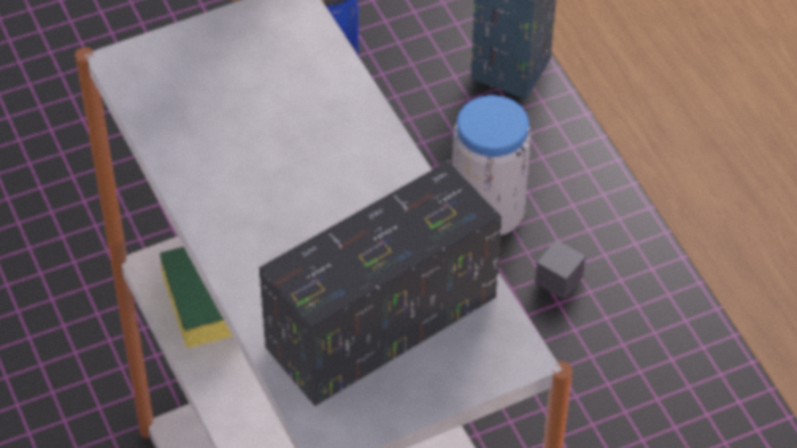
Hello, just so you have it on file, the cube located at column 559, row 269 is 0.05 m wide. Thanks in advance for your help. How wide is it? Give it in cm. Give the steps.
Actual span = 5.0 cm (given)
No estimate is needed, so the answer is 5.0 cm.
